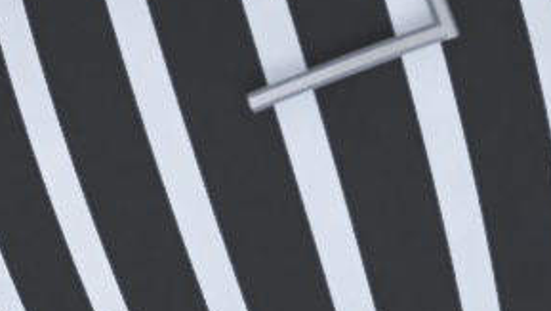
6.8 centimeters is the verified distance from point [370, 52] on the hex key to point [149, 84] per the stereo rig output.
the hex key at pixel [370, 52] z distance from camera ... 16.5 centimeters.
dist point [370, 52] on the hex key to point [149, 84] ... 6.8 centimeters.
